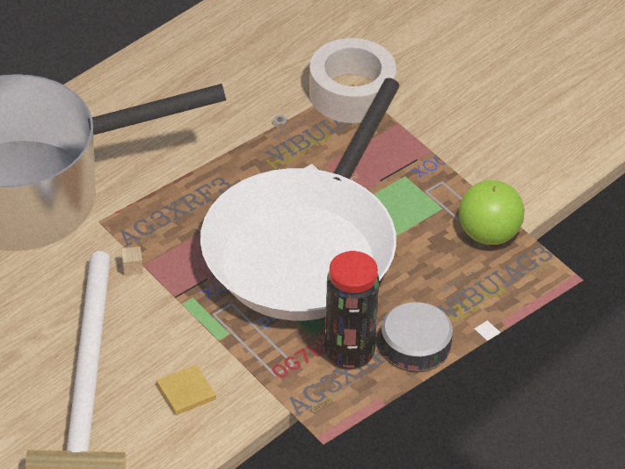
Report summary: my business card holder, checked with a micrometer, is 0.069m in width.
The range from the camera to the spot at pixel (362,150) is 2.77m.
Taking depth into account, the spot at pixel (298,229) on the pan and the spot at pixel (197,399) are 0.3m apart.
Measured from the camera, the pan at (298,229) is 2.74m away.
